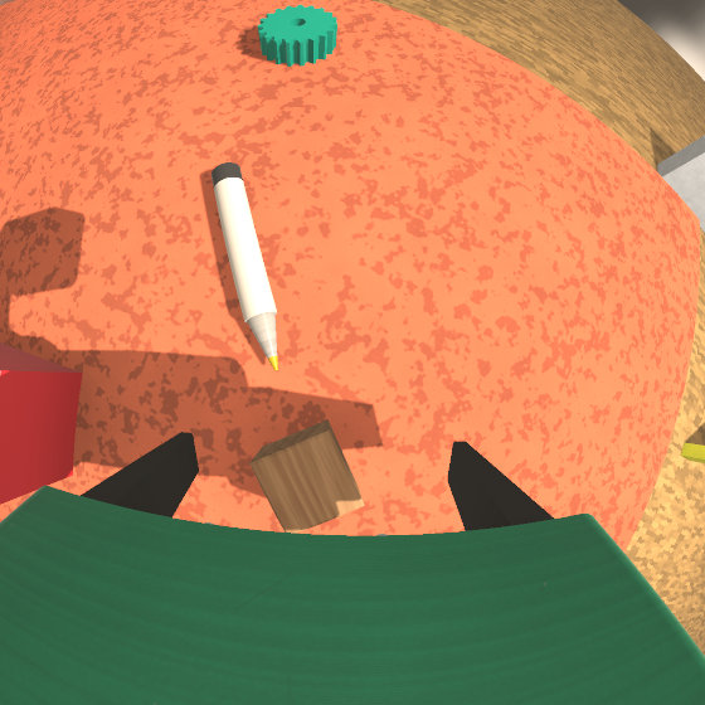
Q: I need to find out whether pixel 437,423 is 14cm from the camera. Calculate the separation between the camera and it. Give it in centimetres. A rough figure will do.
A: 16
